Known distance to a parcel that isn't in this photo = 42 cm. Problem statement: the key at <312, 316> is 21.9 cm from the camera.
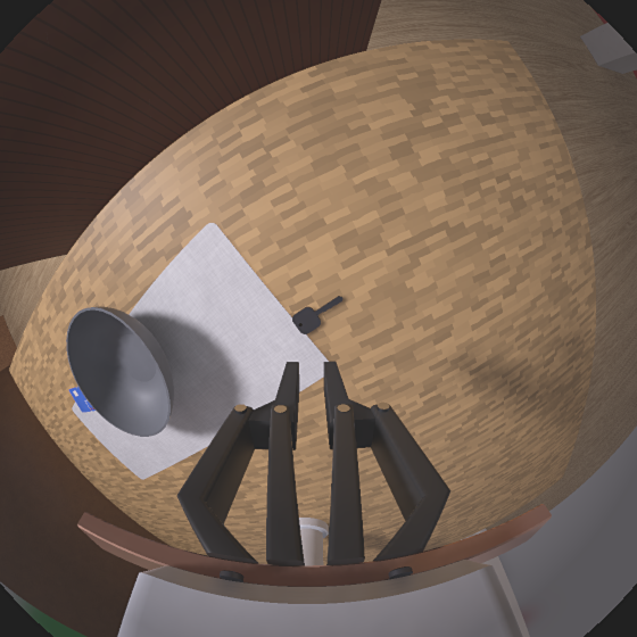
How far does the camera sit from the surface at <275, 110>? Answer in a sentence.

The surface at <275, 110> has a depth from the camera of 16.6 cm.

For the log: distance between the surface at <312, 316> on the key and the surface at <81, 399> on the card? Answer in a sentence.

Taking depth into account, the surface at <312, 316> on the key and the surface at <81, 399> on the card are 38.1 cm apart.

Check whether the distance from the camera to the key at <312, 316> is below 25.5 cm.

Yes.

